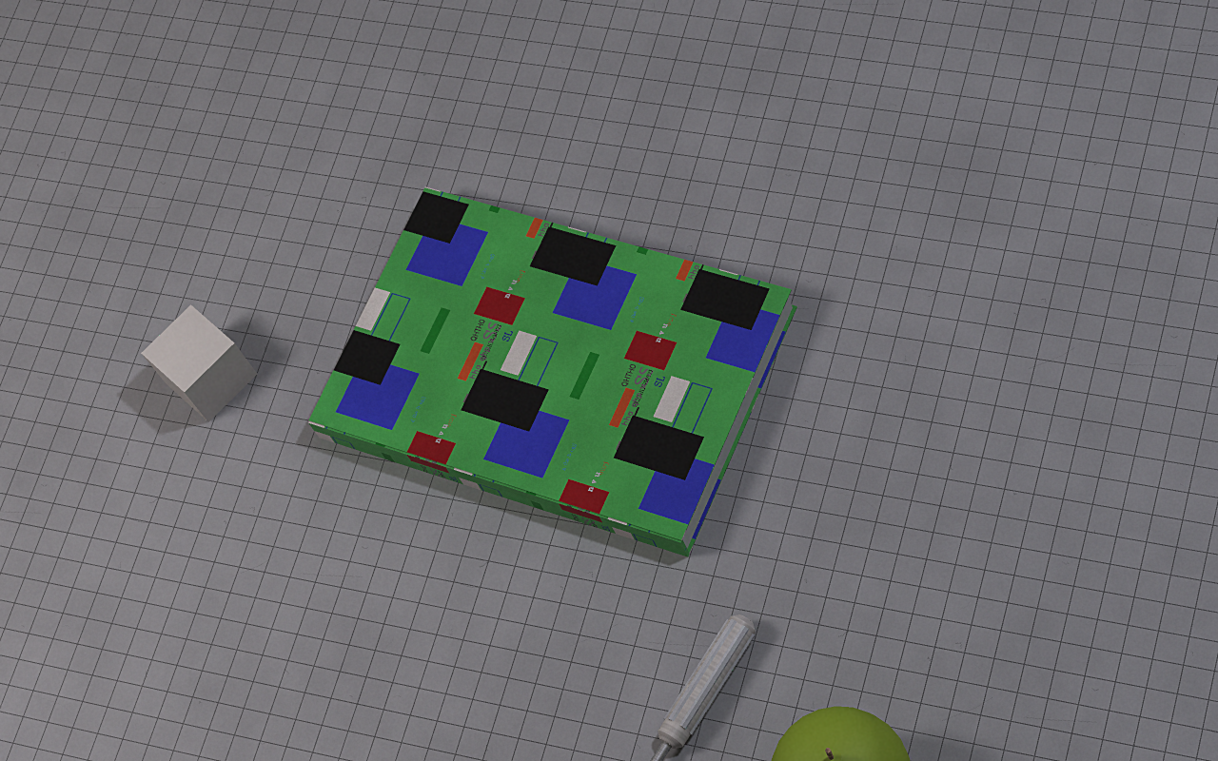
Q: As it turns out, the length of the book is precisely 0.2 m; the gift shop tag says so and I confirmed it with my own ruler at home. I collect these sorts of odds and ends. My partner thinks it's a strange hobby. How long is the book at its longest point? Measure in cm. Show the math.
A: Physical size = 20.0 cm (given)
There's nothing to calculate: the length is 20.0 cm.
